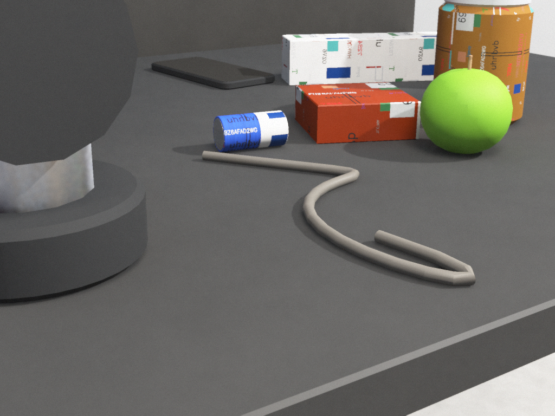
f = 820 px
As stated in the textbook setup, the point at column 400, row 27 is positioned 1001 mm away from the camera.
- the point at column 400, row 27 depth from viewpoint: 1001 mm.
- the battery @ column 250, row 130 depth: 494 mm.
